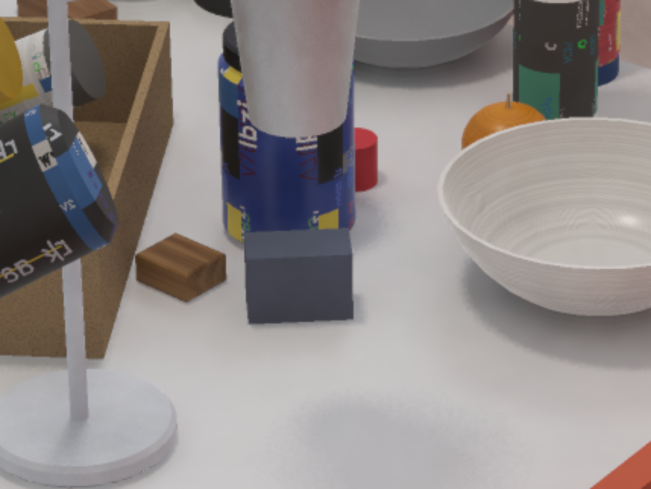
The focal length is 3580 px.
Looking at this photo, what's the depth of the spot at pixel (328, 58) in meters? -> 1.94 meters
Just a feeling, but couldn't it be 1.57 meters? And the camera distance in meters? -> 1.94 meters
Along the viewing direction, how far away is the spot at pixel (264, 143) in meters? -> 2.17 meters
